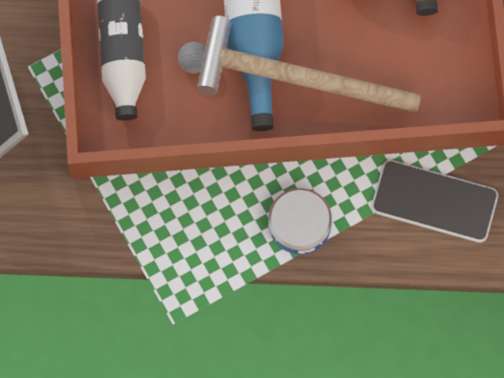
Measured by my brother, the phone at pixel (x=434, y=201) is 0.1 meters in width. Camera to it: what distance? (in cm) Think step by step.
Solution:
Physical size = 10.0 cm (your figure)
Endpoints: (427, 228), (442, 174)
Size in the image = sqrt((442 - 427)^2 + (228 - 174)^2) = 56 px
Focal length: about 2550 px
Distance from the camera = focal length * physical size / size in the image = 2550 * 10.0 / 56 = 455.4 cm
